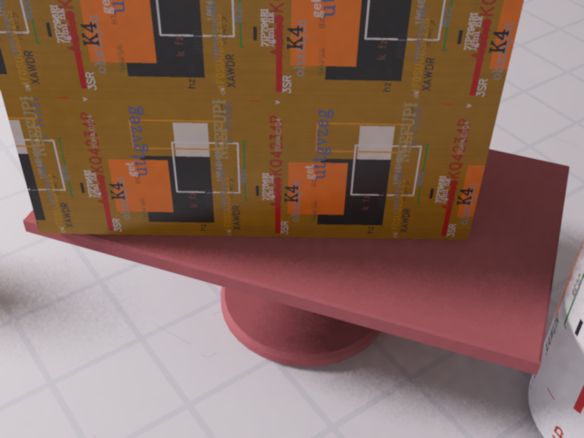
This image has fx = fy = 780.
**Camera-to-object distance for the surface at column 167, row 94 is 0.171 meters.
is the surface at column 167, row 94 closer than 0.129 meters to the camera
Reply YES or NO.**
NO

